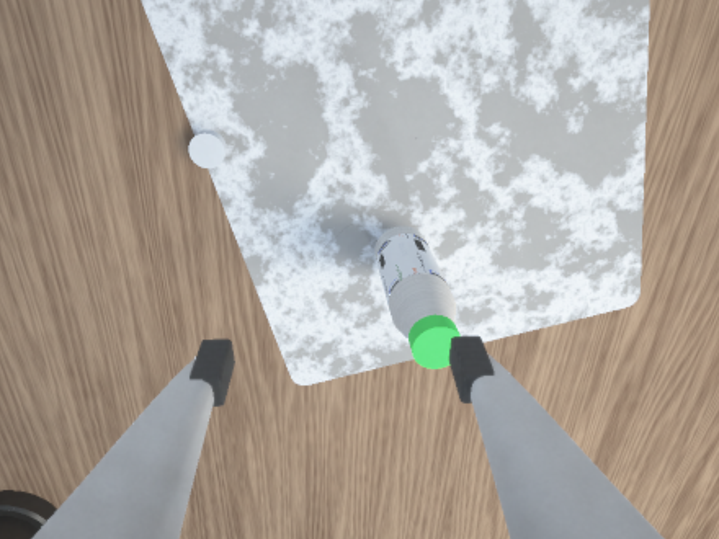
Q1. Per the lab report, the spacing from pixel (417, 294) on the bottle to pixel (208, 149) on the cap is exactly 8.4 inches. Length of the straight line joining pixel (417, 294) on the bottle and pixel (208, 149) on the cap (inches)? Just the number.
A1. 8.4

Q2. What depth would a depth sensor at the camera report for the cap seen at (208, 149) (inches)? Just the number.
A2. 17.1

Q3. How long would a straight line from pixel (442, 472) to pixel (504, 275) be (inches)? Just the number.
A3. 11.5

